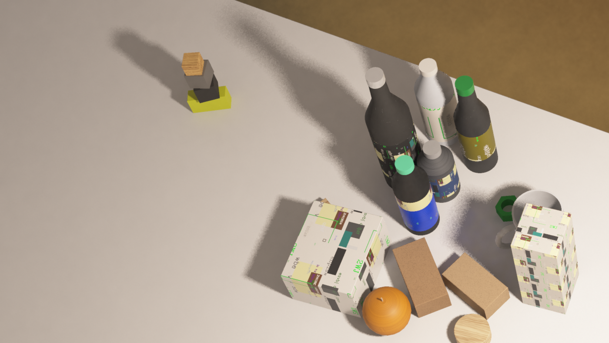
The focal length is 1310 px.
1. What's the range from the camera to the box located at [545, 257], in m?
1.96 m
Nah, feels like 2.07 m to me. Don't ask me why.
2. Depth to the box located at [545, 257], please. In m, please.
1.96 m
